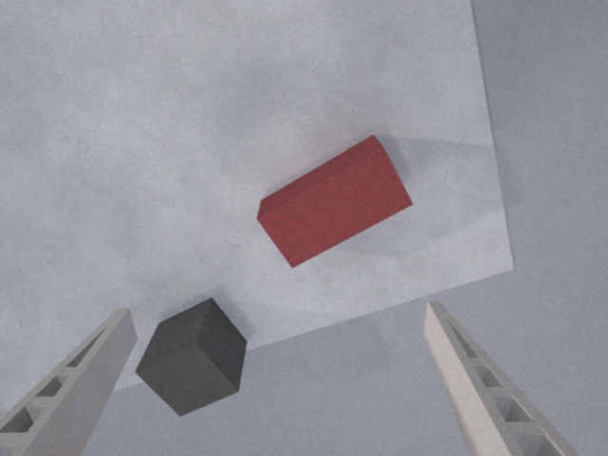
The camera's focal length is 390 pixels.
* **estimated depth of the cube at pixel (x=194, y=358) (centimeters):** 21.6
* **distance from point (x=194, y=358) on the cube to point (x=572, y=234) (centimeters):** 23.6
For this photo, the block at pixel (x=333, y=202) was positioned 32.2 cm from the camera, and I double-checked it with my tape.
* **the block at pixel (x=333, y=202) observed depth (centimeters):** 32.2
